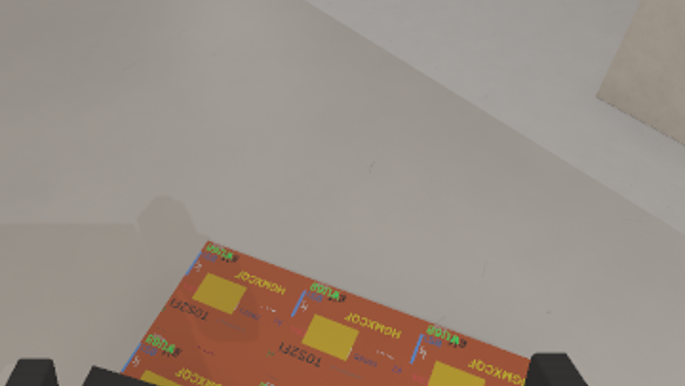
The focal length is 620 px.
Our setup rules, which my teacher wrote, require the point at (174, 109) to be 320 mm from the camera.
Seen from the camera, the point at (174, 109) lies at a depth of 362 mm.
